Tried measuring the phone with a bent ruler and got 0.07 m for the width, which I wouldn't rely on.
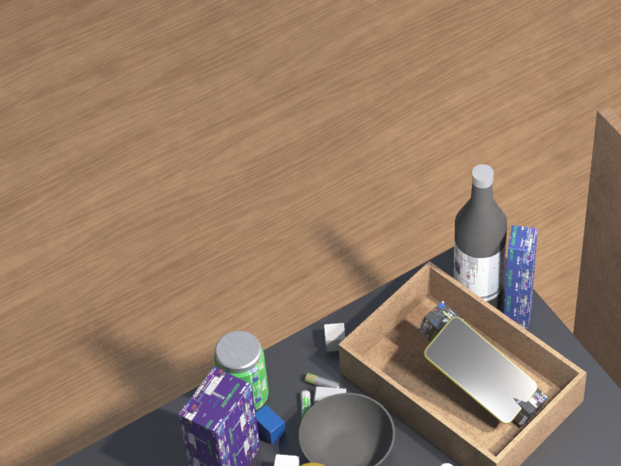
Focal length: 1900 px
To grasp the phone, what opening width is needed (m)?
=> Roughly 0.08 m
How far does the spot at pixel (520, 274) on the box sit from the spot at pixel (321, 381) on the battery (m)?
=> Roughly 0.33 m
